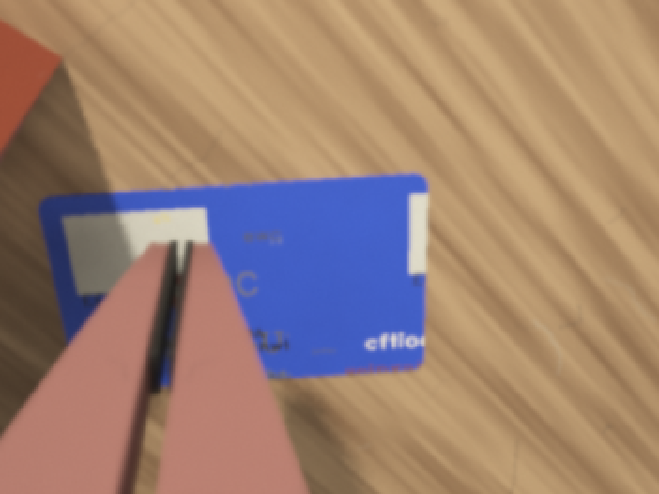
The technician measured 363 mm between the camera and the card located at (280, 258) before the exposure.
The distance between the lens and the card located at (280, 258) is 363 mm.
